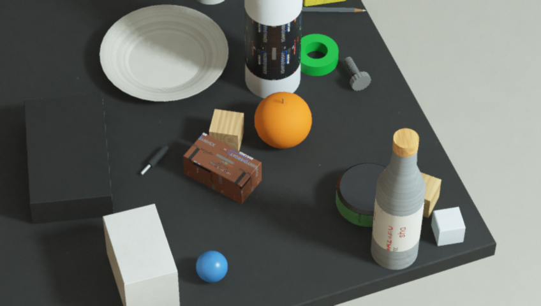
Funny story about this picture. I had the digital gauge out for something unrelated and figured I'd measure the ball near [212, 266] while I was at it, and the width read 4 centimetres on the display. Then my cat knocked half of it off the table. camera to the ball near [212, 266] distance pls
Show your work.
Physical size = 4.0 cm, as given
Edge pixels: (200, 277), (222, 255)
Apparent size = √((222 - 200)² + (277 - 255)²) = 31 px
Focal length ≈ 1750 px
Distance from the camera = focal length · physical size / apparent size = 1750 · 4.0 / 31 = 225.8 cm
